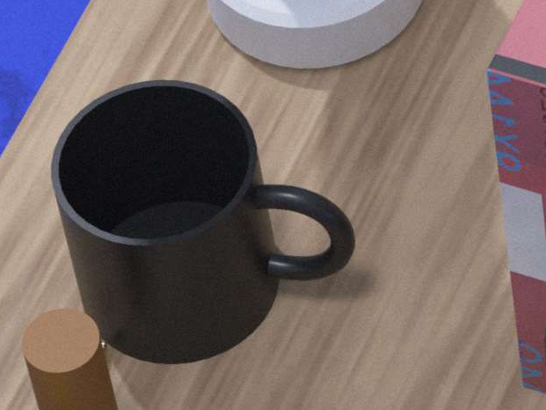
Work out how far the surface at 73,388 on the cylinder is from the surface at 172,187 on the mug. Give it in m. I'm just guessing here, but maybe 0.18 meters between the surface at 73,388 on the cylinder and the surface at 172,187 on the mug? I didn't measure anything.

0.14

